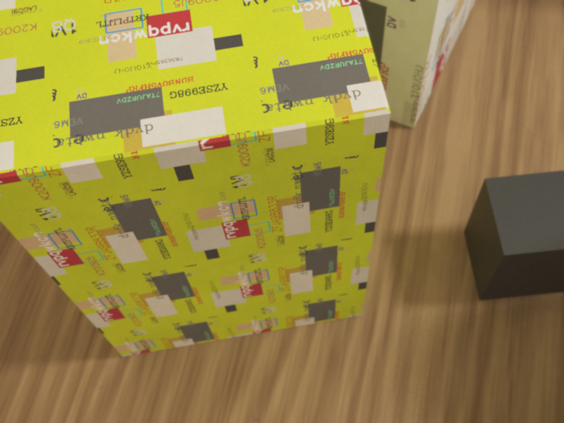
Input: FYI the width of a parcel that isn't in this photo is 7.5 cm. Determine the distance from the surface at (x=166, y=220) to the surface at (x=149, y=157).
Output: approximately 3.2 cm
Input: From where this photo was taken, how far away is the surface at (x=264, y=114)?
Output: approximately 17.3 cm
